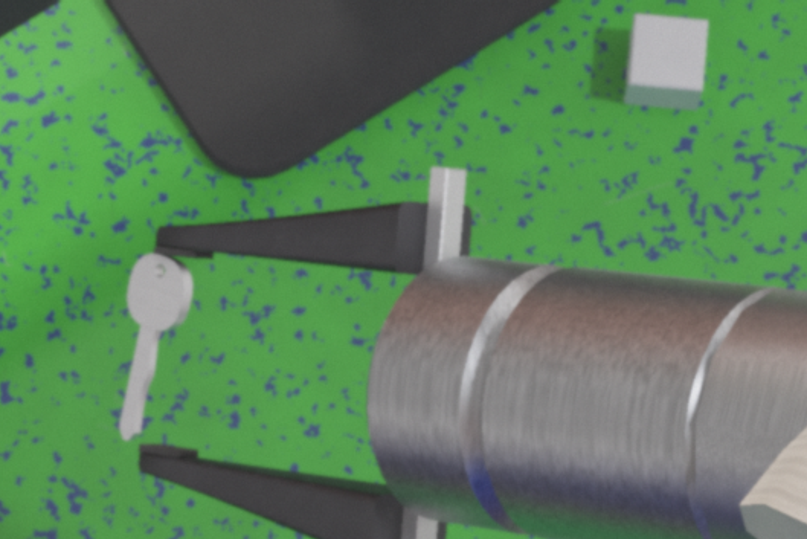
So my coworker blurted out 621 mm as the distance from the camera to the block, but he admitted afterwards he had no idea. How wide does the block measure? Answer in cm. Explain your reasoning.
Distance from the camera ~ 136.1 cm
Edge pixels: (629, 58), (704, 65)
Apparent span = sqrt((704 - 629)**2 + (65 - 58)**2) = 75 px
Focal length ~ 3470 px
Actual span = distance from the camera * apparent span / focal length = 136.1 * 75 / 3470 = 2.9 cm
